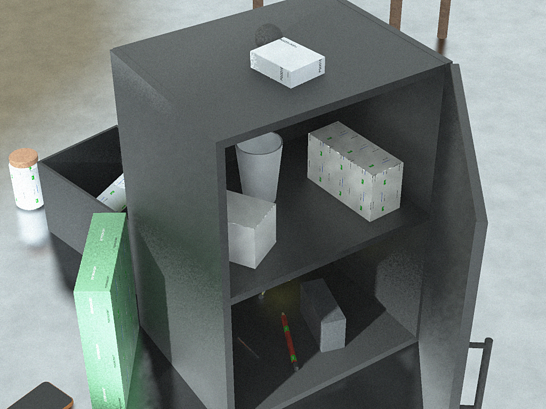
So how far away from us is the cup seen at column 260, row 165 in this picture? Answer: 5.1 feet
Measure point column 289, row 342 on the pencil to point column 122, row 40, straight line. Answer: 4.3 feet
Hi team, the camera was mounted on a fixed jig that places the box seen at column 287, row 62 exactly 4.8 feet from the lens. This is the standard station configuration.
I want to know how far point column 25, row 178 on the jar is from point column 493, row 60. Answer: 4.5 feet
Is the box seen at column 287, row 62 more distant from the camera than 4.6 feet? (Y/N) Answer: Y
